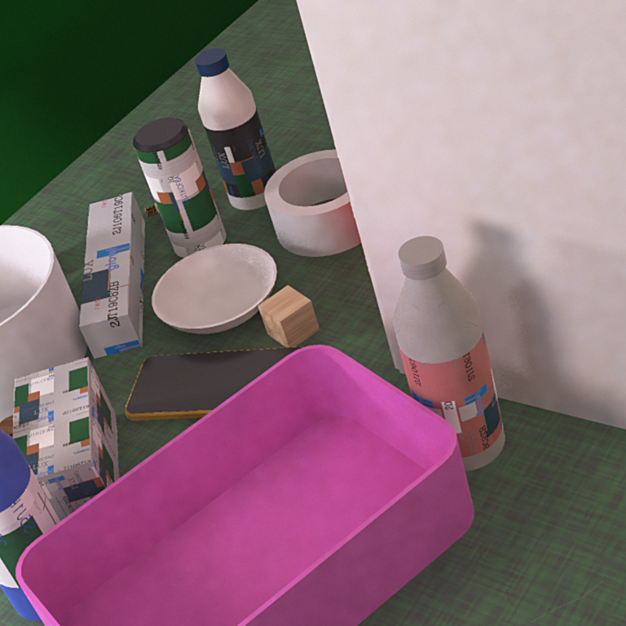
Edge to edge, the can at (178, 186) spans 51 mm.
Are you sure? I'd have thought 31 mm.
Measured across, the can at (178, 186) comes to 51 mm.
